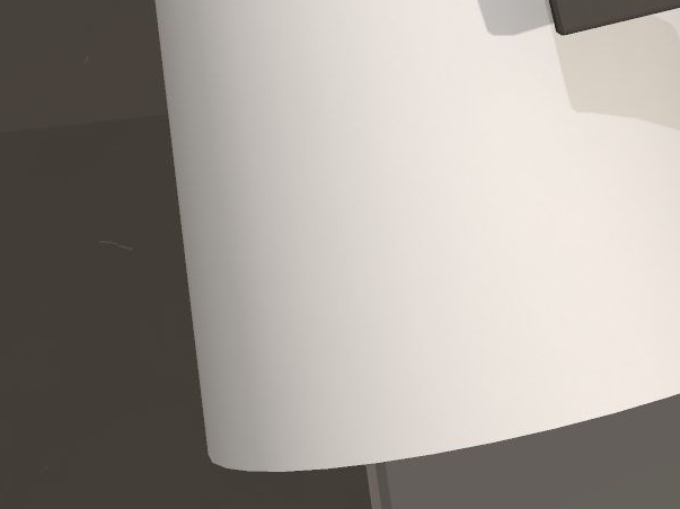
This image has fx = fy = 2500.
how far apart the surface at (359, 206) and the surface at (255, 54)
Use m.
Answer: About 0.024 m.
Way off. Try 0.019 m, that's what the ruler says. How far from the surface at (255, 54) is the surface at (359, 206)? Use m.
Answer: From what you told me, 0.019 m.
